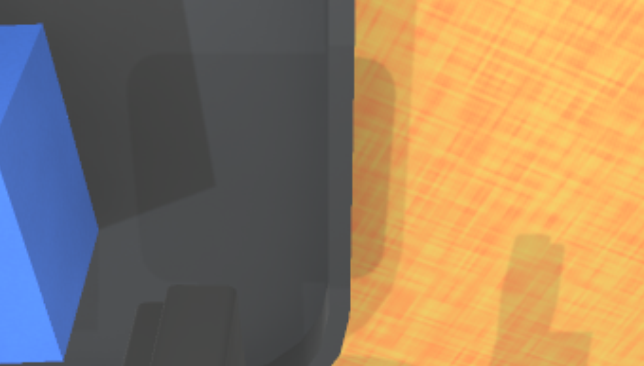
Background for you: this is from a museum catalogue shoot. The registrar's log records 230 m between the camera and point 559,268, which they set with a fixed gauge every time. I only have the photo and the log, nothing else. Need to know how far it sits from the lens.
That 230 m doesn't fit this picture. I'd estimate 230 mm.
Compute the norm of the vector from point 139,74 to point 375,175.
49 mm
